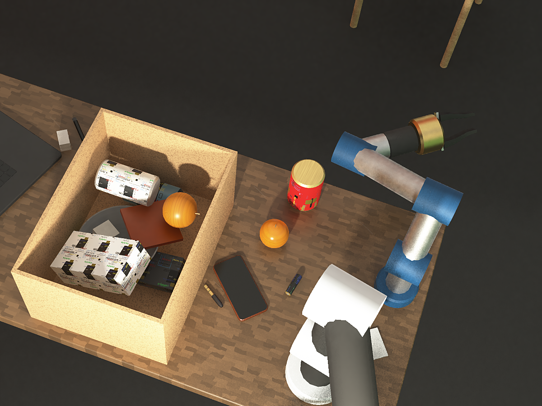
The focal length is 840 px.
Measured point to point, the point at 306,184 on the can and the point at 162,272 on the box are 0.4m apart.
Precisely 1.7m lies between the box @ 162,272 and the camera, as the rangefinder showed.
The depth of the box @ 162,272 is 1.7m.
